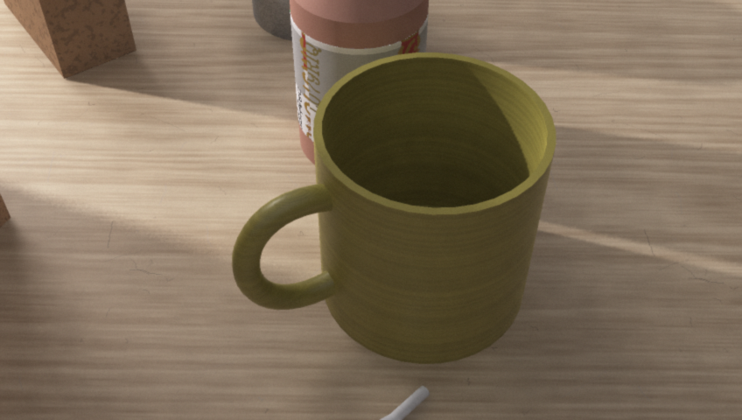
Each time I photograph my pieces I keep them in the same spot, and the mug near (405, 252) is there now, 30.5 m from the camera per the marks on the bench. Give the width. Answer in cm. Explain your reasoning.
30.5 m can't be right, so I'll go by the picture.
Depth ~ 30.5 cm
Edges: (315, 160), (532, 249)
Size in the image = sqrt((532 - 315)**2 + (249 - 160)**2) = 235 px
Focal length ~ 870 px
Physical size = depth * size in the image / focal length = 30.5 * 235 / 870 = 8.2 cm
